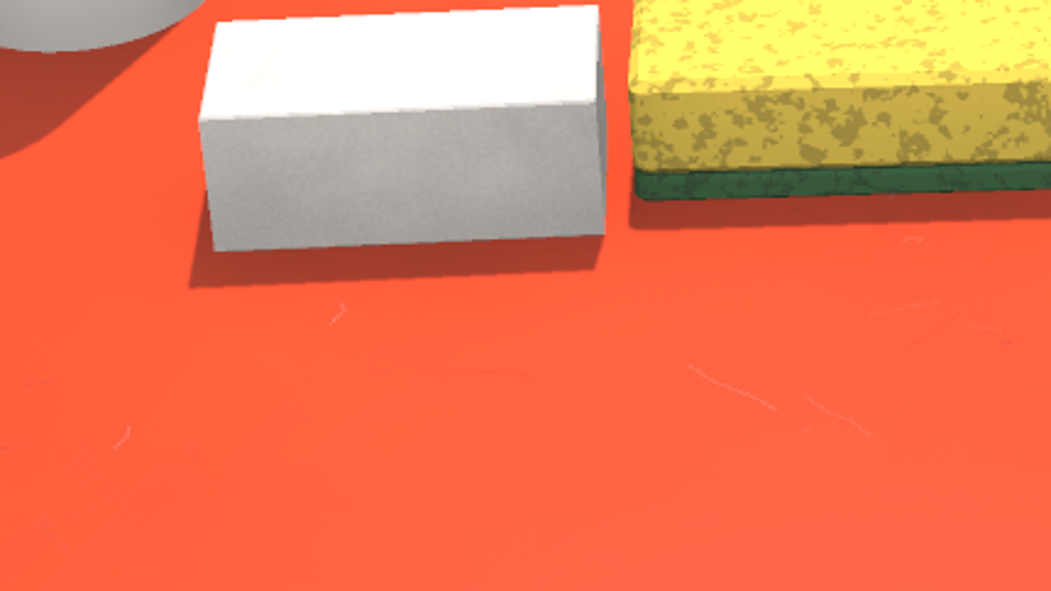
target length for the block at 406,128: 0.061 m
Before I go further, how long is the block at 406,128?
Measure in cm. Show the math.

Depth ≈ 87.0 cm
Endpoints: (202, 137), (605, 119)
Size in pixels = √((605 − 202)² + (137 − 119)²) = 403 px
Focal length ≈ 4520 px
Real size = depth × size in pixels ÷ focal length = 87.0 × 403 ÷ 4520 = 7.8 cm
